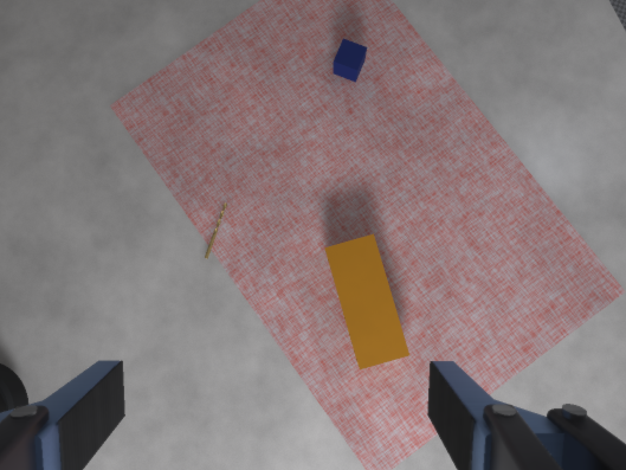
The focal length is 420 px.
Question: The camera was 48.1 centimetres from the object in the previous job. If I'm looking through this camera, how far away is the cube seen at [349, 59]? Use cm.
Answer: 39

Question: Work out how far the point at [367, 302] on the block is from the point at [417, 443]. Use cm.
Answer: 13.8

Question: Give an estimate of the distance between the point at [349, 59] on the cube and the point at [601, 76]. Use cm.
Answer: 24.6

